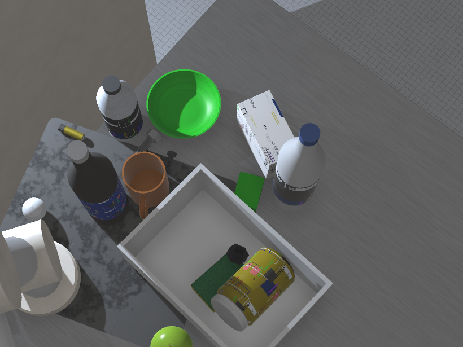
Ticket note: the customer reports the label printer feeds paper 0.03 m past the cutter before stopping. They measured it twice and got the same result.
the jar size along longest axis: 0.15 m
